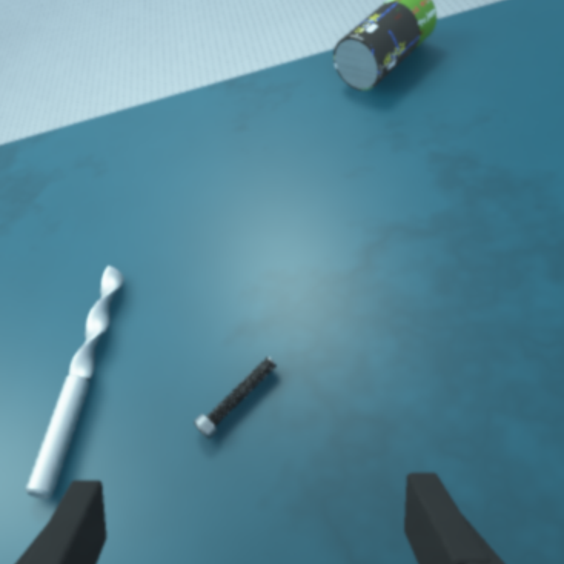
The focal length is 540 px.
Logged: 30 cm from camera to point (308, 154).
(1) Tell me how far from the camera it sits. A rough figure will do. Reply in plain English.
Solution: The camera is 30 cm from point (308, 154).
